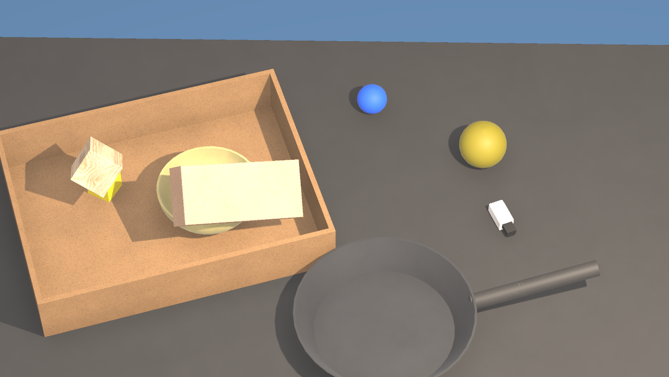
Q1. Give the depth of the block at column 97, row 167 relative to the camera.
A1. 2.47 m

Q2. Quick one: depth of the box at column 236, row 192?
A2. 2.44 m

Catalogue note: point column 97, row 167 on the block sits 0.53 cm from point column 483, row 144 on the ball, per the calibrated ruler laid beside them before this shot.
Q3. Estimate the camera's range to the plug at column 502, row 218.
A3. 2.53 m

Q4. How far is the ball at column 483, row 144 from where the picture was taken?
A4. 2.55 m

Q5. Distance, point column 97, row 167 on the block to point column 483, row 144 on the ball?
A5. It looks closer to 0.53 m, so I'd double-check that 0.53 cm.

